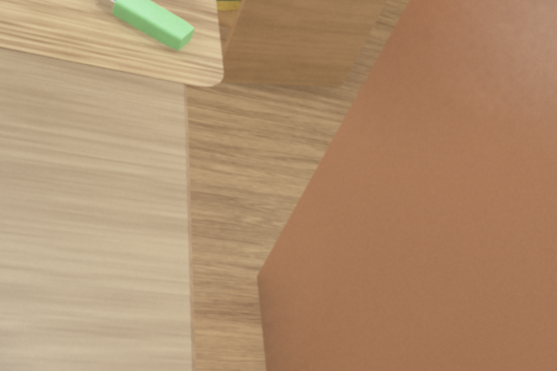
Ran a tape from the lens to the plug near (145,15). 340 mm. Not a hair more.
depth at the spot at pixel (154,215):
277 mm.
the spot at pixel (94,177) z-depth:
279 mm.
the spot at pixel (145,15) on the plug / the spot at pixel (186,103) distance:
48 mm.
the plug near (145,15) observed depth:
340 mm.
